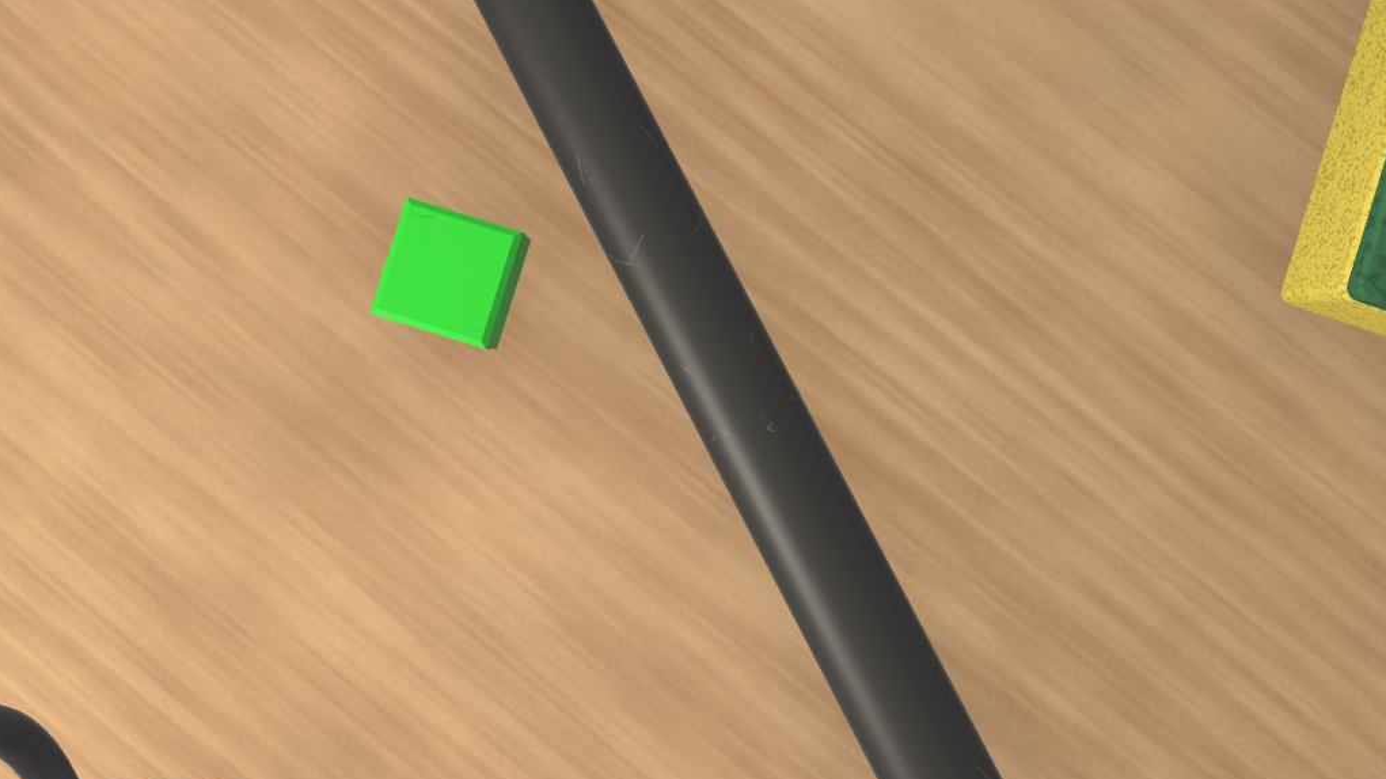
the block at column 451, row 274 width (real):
2.9 centimeters.
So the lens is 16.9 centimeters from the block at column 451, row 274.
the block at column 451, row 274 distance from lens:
16.9 centimeters.
